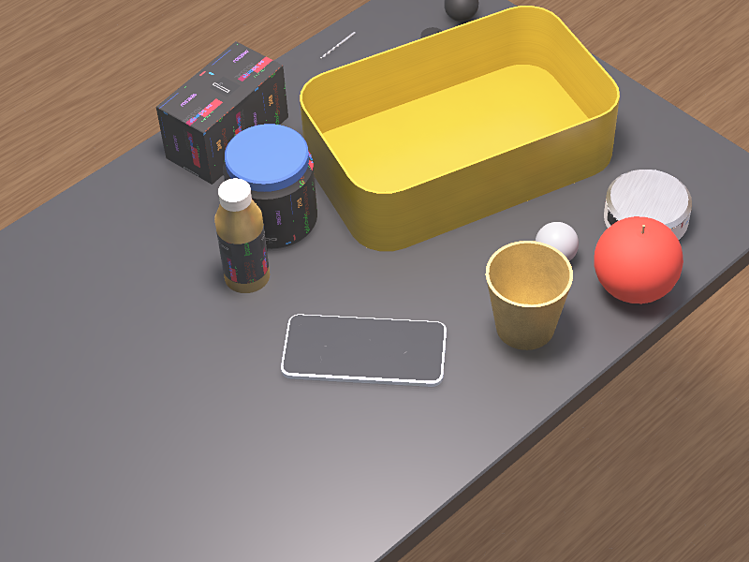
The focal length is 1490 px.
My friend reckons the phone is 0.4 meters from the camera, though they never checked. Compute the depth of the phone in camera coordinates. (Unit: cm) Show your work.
Real size ≈ 15.1 cm
Edges: (285, 345), (444, 354)
Size in the image = sqrt((444 - 285)^2 + (354 - 345)^2) = 159 px
Distance = focal length * real size / size in the image = 1490 * 15.1 / 159 = 141.5 cm
